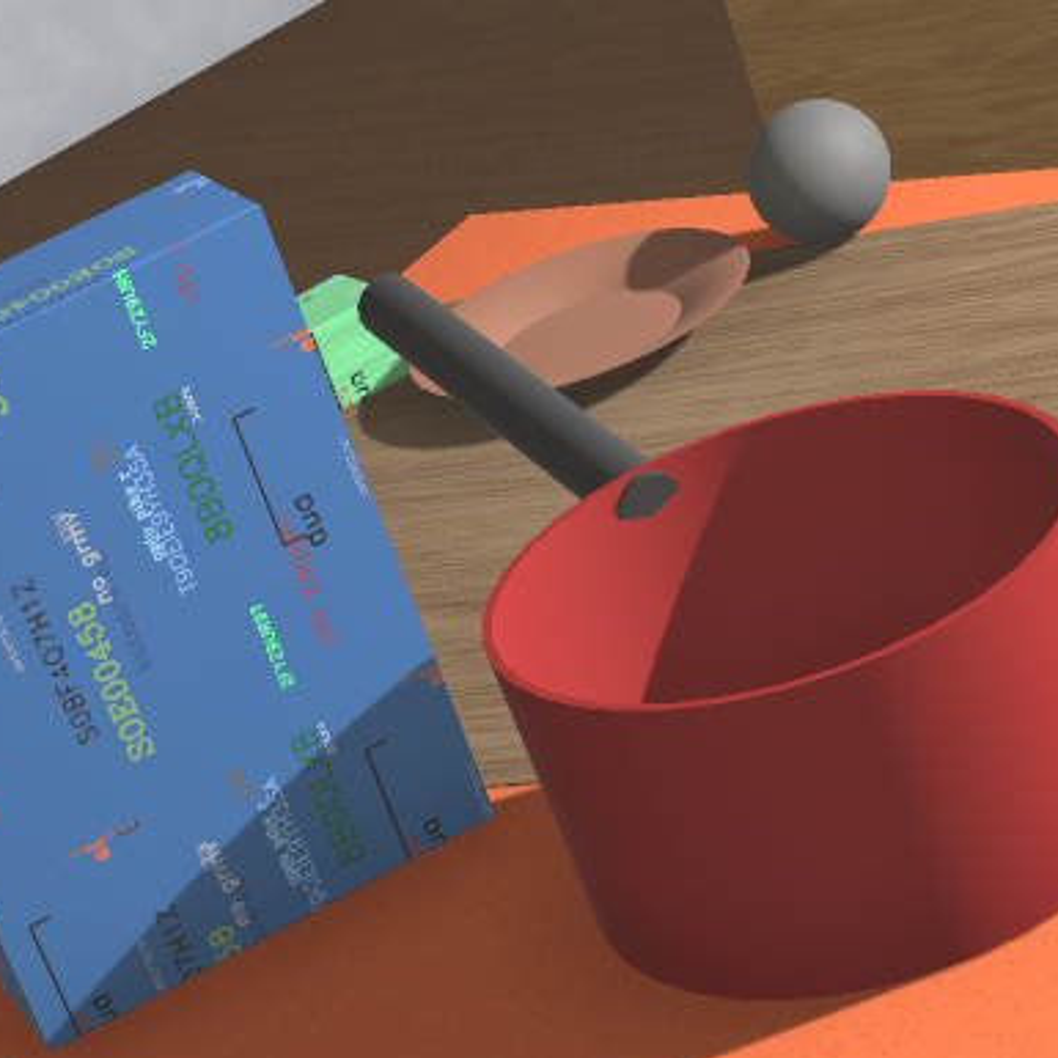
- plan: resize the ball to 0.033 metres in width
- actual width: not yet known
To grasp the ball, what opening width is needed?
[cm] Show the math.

Depth: about 137.2 cm
Edge pixels: (746, 171), (888, 171)
Apparent size = 888 - 746 = 142 px
Focal length: about 3510 px
Real size = depth * apparent size / focal length = 137.2 * 142 / 3510 = 5.6 cm
